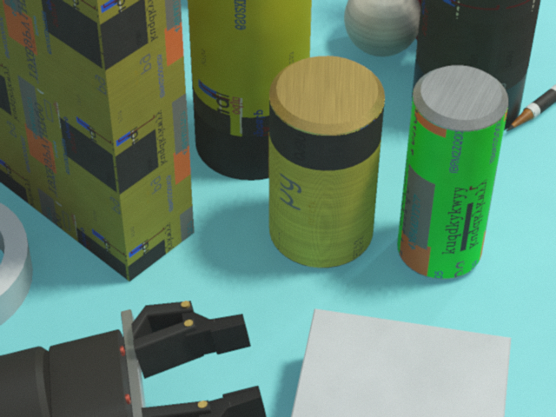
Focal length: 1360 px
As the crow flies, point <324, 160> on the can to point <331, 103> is 3.2 cm.
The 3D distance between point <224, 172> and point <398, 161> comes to 11.6 cm.
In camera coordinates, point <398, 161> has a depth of 90.4 cm.
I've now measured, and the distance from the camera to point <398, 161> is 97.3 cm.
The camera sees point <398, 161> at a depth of 97.3 cm.
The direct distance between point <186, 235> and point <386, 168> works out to 15.5 cm.
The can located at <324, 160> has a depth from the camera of 82.4 cm.
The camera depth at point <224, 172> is 95.9 cm.
